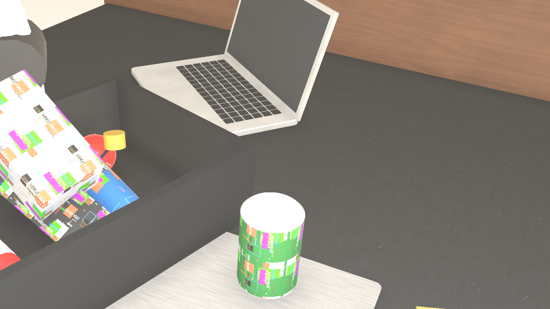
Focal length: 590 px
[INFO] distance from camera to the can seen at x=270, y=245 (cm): 66
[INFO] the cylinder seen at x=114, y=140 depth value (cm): 82
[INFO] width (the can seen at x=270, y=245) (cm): 7
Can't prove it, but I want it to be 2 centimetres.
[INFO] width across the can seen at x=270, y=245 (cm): 7
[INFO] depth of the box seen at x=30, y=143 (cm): 69
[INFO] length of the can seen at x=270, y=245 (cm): 13
